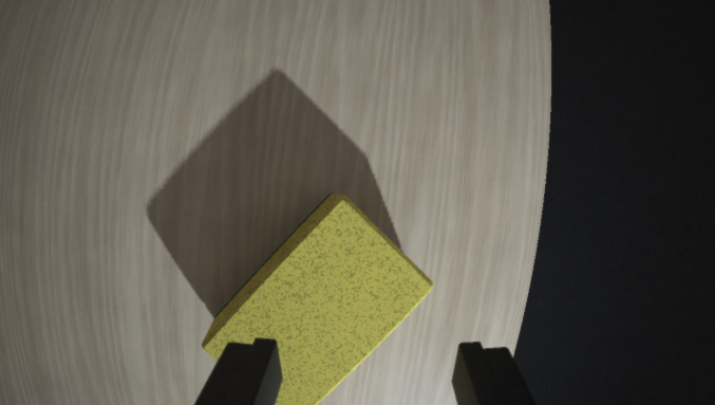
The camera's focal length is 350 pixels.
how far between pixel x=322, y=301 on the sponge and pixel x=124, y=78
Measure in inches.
About 6.2 in.

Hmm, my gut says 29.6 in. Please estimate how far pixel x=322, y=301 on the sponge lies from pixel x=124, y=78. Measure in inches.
About 6.2 in.

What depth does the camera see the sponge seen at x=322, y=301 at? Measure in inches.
About 5.8 in.

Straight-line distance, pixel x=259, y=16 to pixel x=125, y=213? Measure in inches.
About 5 in.

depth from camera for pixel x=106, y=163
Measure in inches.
About 6.2 in.

